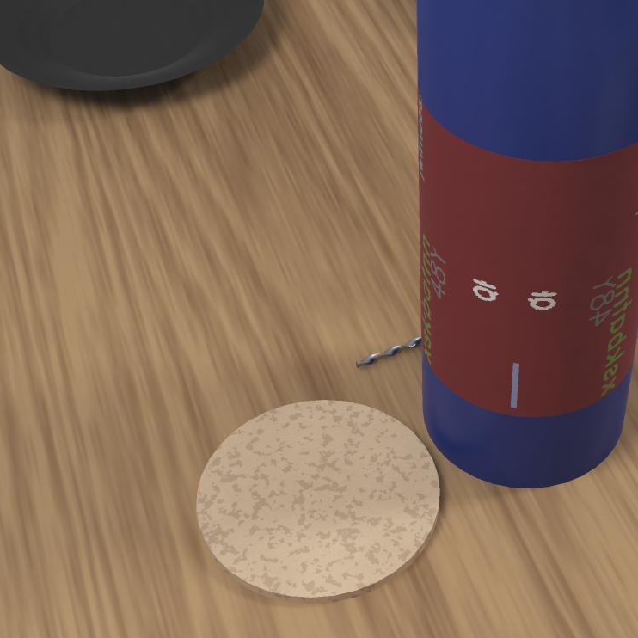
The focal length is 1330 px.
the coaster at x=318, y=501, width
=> 85 mm.
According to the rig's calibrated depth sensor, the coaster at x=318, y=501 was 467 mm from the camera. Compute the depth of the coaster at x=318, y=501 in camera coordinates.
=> 467 mm.
